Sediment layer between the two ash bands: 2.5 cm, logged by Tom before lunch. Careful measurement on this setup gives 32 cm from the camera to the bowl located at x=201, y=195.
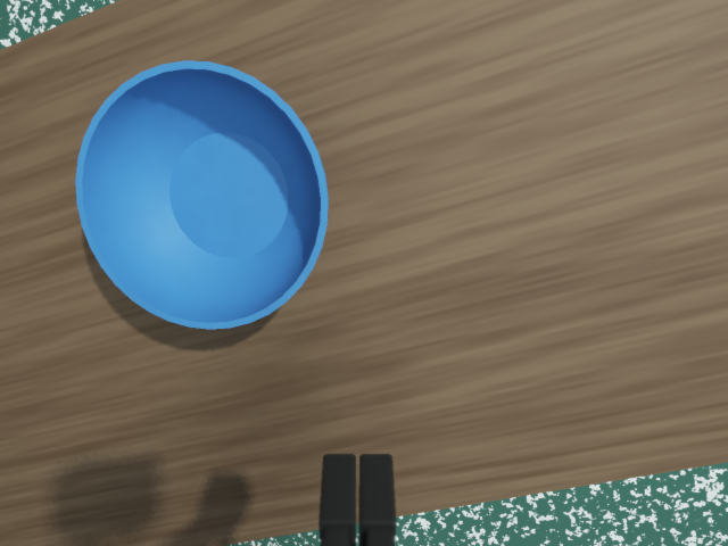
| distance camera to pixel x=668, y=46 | 27.1 cm |
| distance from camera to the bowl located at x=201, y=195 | 32 cm |
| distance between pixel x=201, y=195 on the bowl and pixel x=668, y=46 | 27.3 cm |
